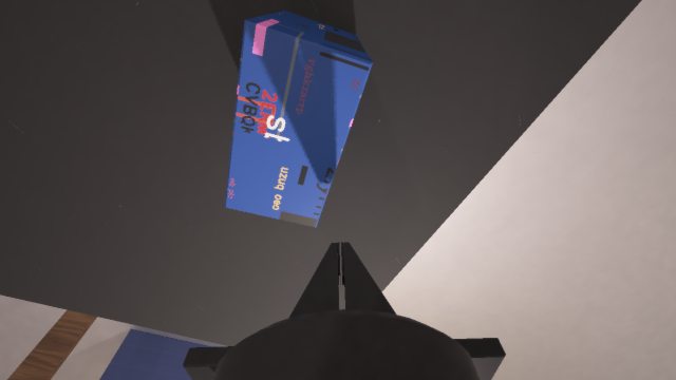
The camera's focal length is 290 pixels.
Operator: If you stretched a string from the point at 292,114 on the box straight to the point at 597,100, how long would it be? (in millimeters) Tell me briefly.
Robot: Just about 1370 millimeters.
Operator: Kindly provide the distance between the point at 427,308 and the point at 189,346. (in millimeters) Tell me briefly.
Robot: Looks like 1552 millimeters.
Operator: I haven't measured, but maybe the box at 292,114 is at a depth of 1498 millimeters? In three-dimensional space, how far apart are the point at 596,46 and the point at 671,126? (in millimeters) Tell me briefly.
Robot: Straight line: 1440 millimeters.
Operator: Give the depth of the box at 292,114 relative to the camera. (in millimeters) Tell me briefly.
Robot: It's 118 millimeters away.
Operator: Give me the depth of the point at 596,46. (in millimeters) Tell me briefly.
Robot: Depth: 193 millimeters.
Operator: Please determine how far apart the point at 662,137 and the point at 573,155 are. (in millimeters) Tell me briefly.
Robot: Around 329 millimeters, point to point.
